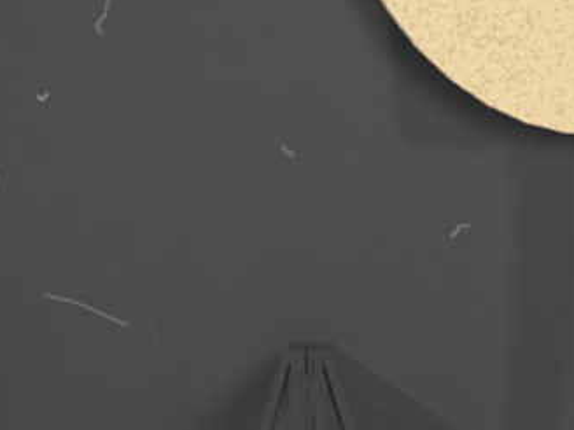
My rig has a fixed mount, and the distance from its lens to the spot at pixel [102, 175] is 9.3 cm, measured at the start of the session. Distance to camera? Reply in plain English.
That's 9.3 cm.
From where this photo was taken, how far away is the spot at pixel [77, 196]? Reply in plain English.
9.5 cm from the camera.
